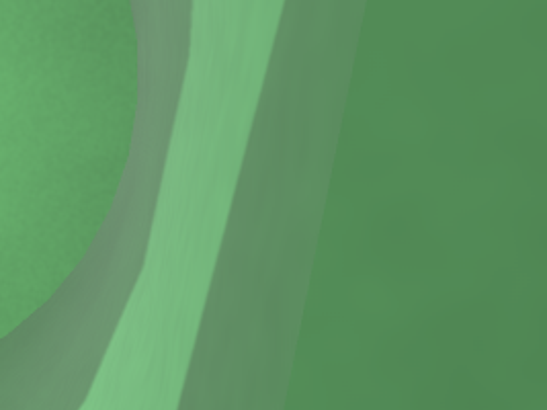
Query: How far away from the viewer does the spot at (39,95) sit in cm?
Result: Roughly 9.5 centimetres from the viewpoint.
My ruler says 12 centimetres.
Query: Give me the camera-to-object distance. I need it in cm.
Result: No need to estimate: it's 12 centimetres.
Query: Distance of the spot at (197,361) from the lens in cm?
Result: It's 1.4 centimetres away.
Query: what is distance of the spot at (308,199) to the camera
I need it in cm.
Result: The camera is 0.8 centimetres from the spot at (308,199).
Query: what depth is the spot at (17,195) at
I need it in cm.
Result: It's 12.1 centimetres away.
